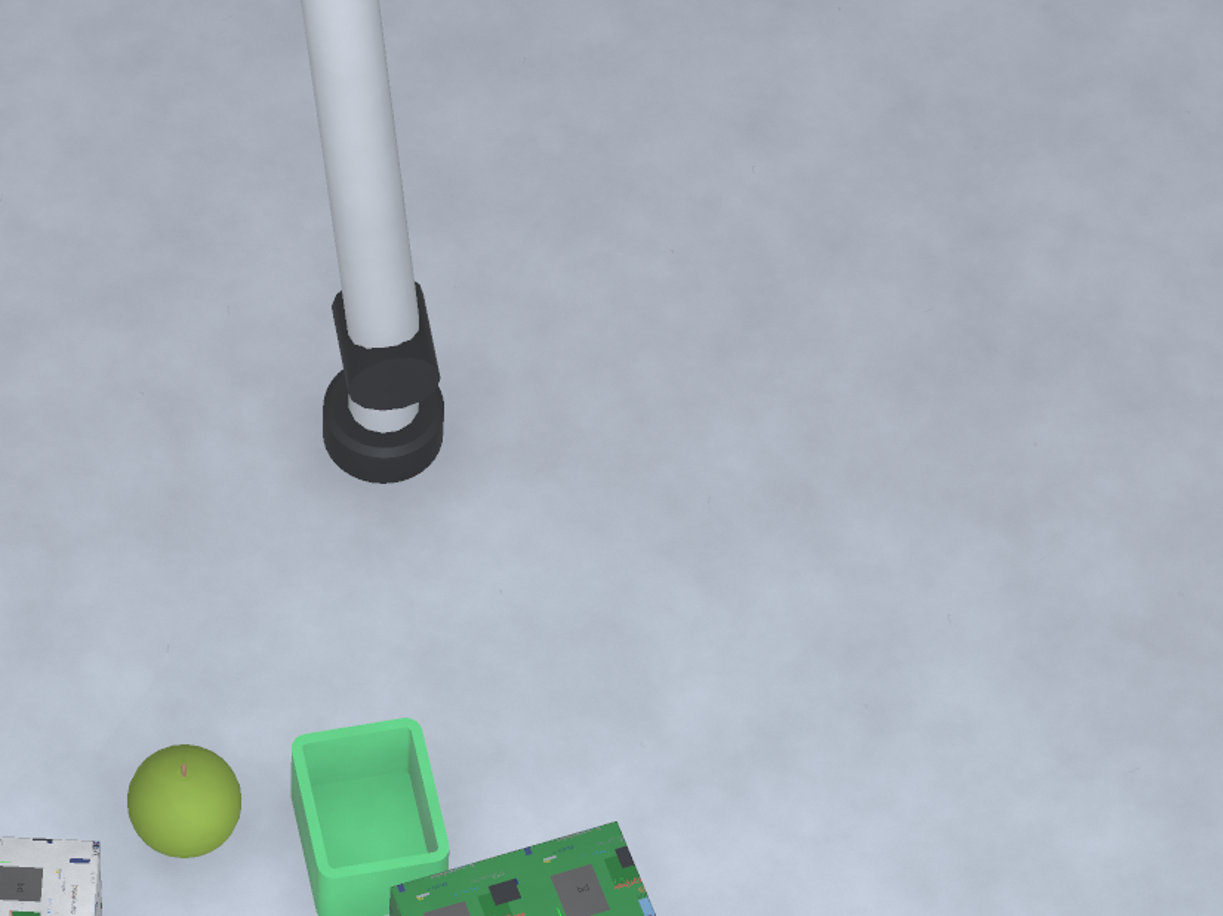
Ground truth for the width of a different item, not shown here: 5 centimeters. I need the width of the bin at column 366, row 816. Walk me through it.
Distance from the camera ≈ 382.7 cm
Endpoints: (299, 834), (439, 804)
Apparent span = √((439 - 299)² + (834 - 804)²) = 143 px
Focal length ≈ 7100 px
True span = distance from the camera · apparent span / focal length = 382.7 · 143 / 7100 = 7.7 cm
